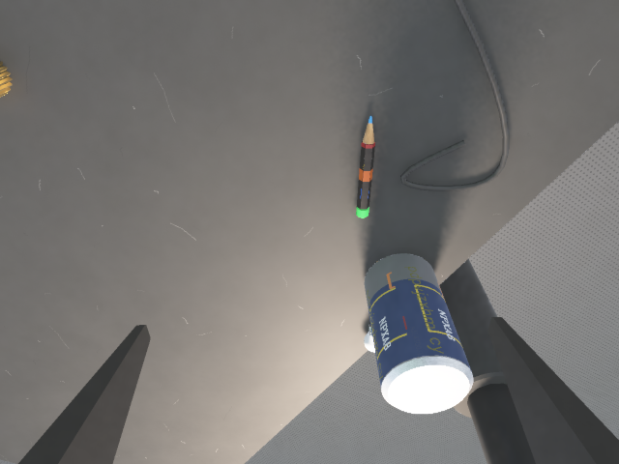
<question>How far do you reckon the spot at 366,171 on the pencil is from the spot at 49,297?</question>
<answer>332mm</answer>
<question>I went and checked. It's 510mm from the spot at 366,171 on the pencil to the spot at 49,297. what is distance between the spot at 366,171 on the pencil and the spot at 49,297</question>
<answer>510mm</answer>
